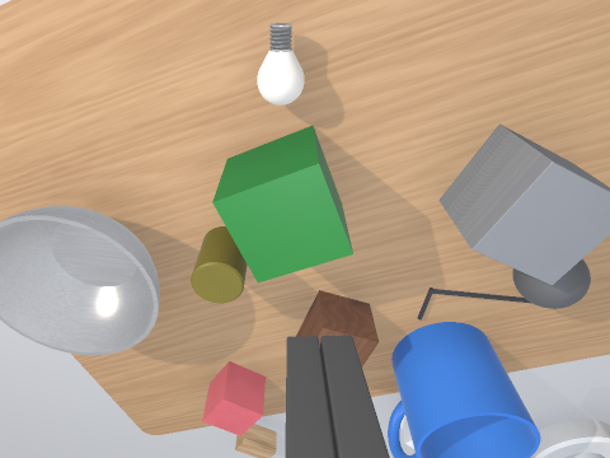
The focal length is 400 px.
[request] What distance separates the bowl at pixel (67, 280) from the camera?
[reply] 28.7 cm from the camera.
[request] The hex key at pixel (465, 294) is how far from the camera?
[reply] That's 31.1 cm.
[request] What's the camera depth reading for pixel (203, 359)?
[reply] Pixel (203, 359) sits about 35 cm away.
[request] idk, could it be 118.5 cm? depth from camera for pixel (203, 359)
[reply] Somewhere near 35 cm.
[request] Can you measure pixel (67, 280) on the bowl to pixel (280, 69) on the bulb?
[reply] It comes to 22.4 cm.
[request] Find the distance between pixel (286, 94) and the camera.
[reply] It's 20.5 cm away.
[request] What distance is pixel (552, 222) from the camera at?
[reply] Estimated at 21.4 cm.
